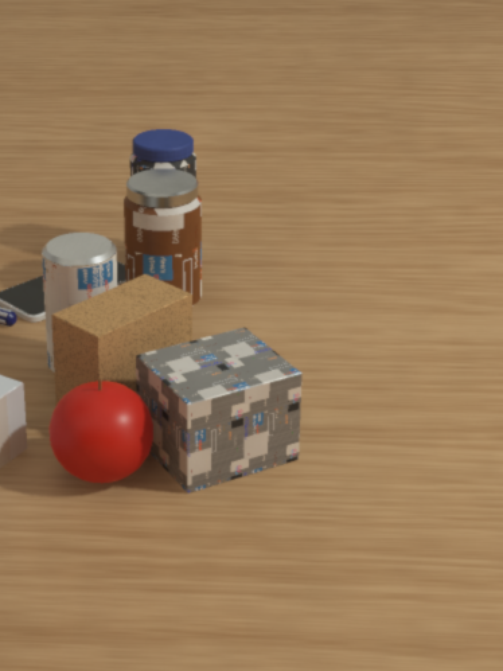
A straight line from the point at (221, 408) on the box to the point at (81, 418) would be 10.9 cm long.
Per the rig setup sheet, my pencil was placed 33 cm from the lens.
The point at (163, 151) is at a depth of 140.2 cm.
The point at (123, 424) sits 109.1 cm from the camera.
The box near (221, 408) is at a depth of 110 cm.
